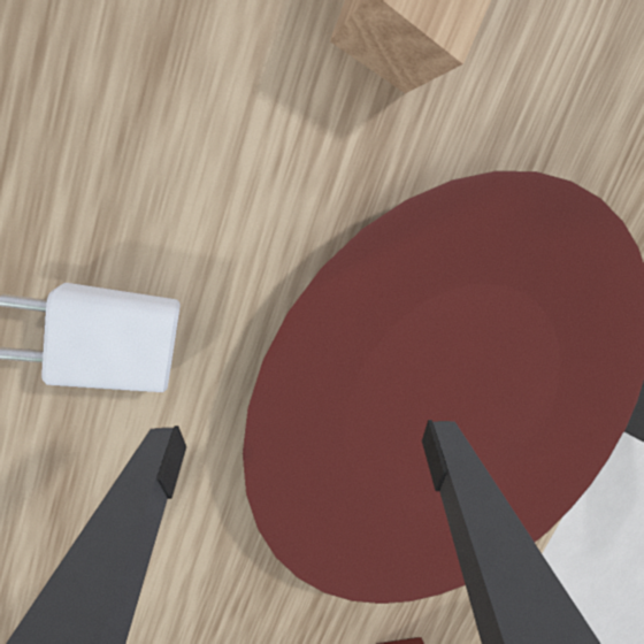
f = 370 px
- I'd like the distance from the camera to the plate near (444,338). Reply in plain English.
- The depth at the plate near (444,338) is 192 mm.
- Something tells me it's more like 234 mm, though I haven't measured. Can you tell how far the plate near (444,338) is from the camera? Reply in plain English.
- The plate near (444,338) is at a depth of 192 mm.
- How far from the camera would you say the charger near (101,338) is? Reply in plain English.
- Relative to the camera, the charger near (101,338) sits at a depth of 127 mm.
